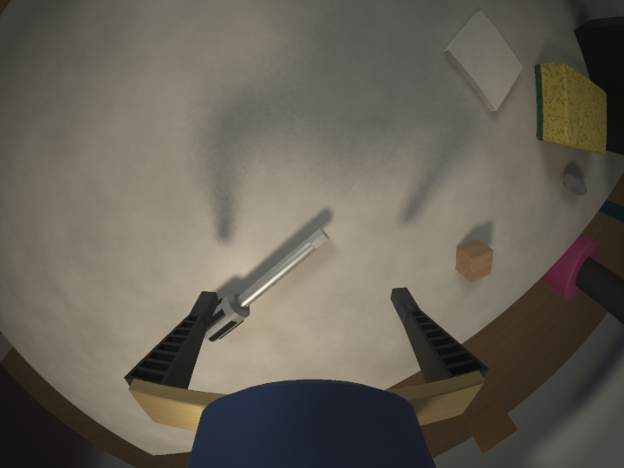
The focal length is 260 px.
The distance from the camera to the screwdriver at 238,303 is 158 mm.
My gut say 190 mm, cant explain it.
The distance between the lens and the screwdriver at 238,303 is 158 mm.
